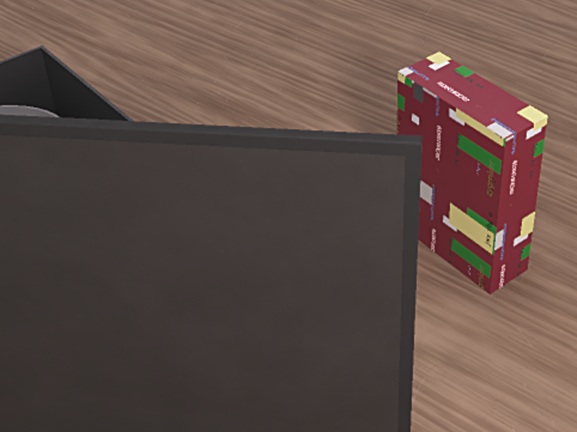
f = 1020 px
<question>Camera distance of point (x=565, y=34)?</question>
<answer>roughly 149 cm</answer>
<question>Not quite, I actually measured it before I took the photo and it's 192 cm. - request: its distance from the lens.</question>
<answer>192 cm</answer>
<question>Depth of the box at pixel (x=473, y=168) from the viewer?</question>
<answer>roughly 131 cm</answer>
